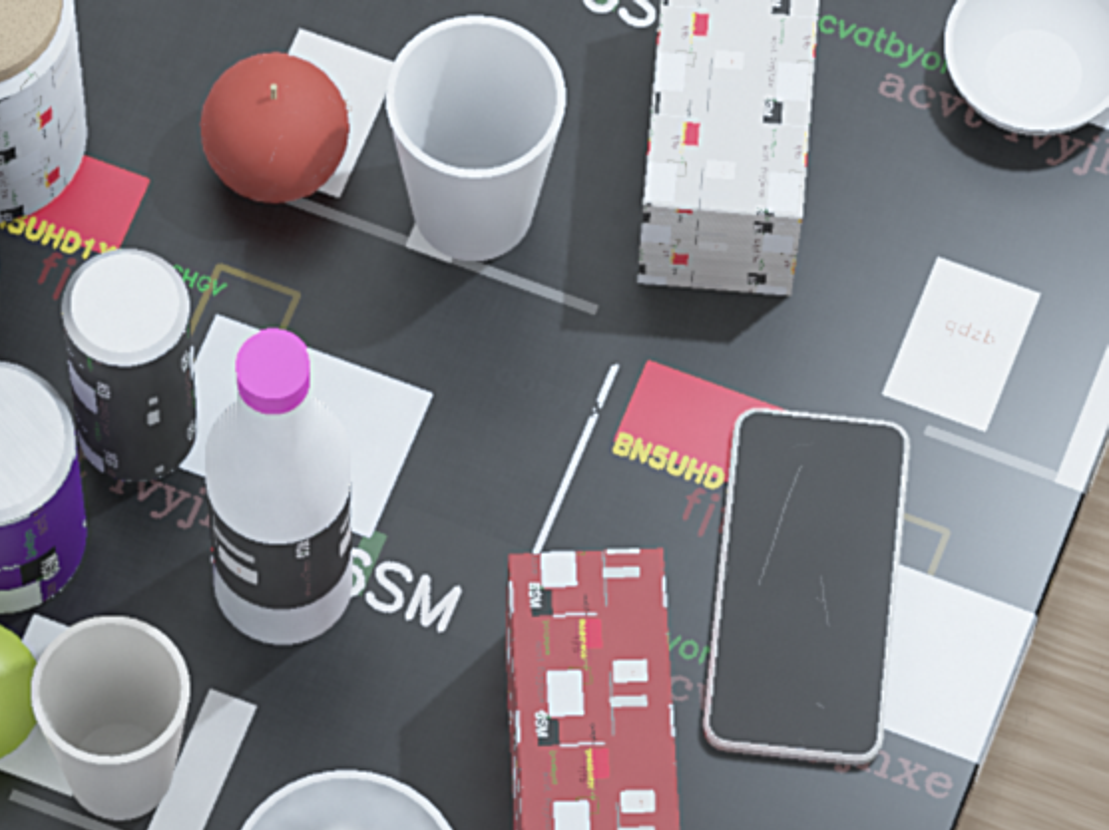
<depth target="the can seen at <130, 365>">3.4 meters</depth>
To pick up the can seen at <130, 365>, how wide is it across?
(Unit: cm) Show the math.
Distance ≈ 340.0 cm (as stated)
Endpoints: (69, 371), (192, 359)
Span in pixels = √((192 − 69)² + (371 − 359)²) = 124 px
Focal length ≈ 6140 px
Actual span = distance × span in pixels ÷ focal length = 340.0 × 124 ÷ 6140 = 6.9 cm
